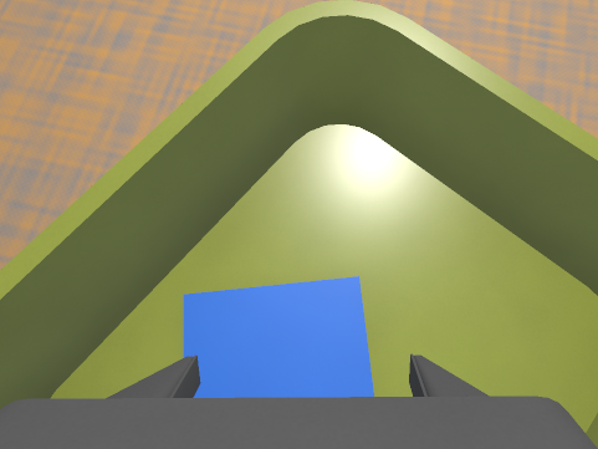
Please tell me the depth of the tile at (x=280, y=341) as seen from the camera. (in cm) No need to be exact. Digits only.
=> 15
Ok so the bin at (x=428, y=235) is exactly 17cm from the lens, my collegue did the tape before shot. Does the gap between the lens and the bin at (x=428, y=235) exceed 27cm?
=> no
